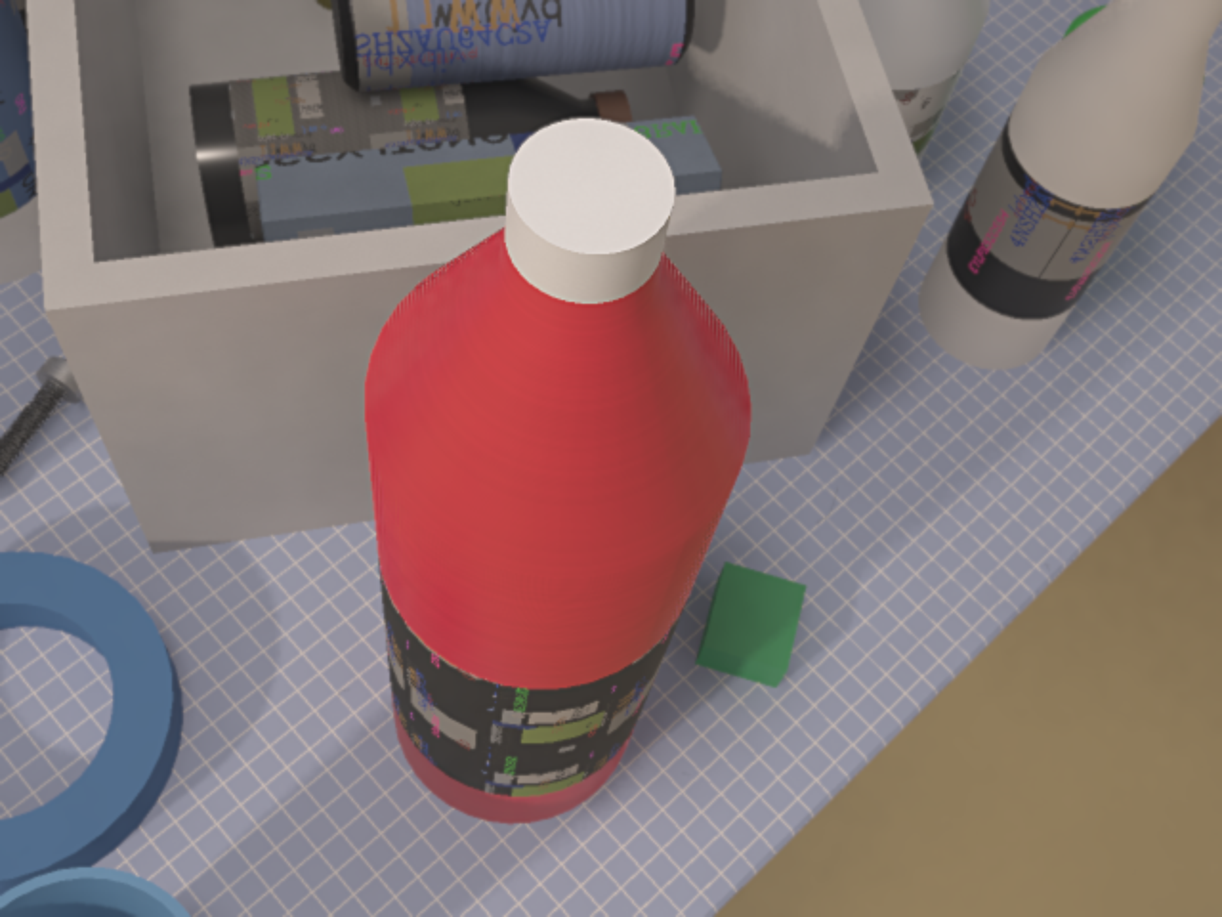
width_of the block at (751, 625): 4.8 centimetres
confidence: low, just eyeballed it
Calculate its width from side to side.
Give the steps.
Distance from the camera ≈ 54.2 cm
Endpoints: (709, 613), (793, 636)
Apparent size = √((793 − 709)² + (636 − 613)²) = 87 px
Focal length ≈ 1470 px
Real size = distance from the camera × apparent size ÷ focal length = 54.2 × 87 ÷ 1470 = 3.2 cm
